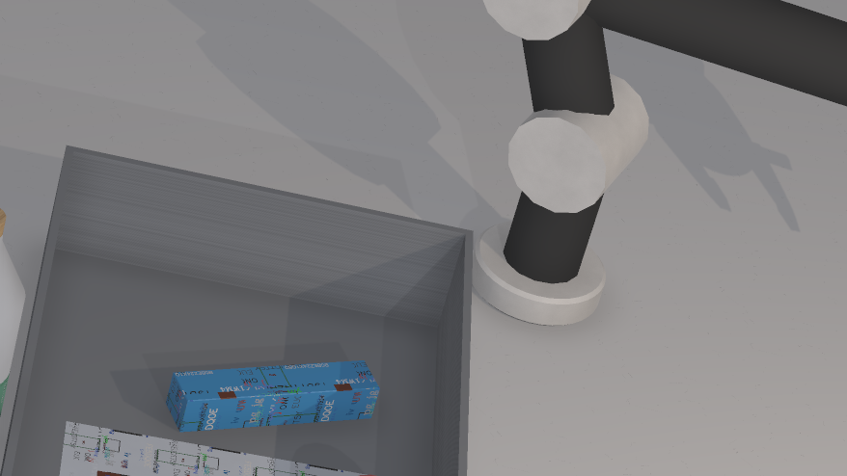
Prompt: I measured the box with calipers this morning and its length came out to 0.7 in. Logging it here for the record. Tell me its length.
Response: I think there's been a mix-up: it looks like 0.7 feet, not 0.7 in.

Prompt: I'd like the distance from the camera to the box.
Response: about 10.6 feet

